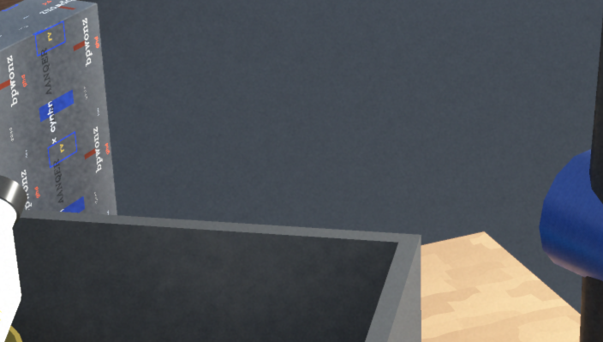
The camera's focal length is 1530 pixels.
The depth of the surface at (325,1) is 397.5 centimeters.
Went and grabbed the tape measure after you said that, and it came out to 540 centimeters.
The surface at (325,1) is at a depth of 540 centimeters.
